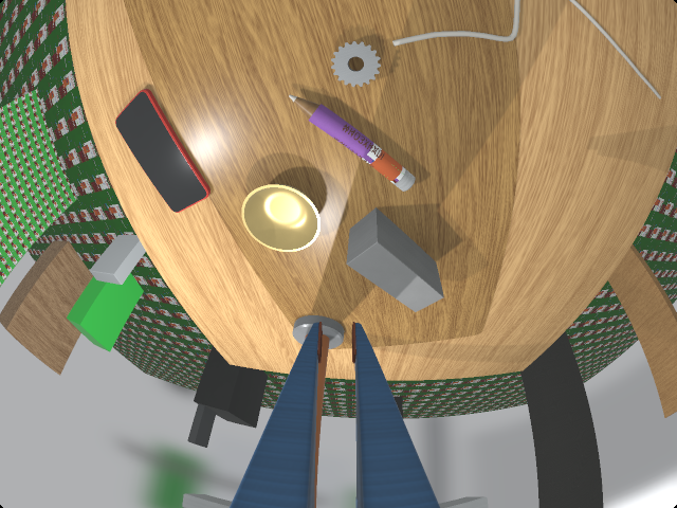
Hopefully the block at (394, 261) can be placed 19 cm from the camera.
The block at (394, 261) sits 24.6 cm from the camera.
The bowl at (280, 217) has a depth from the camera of 28.9 cm.
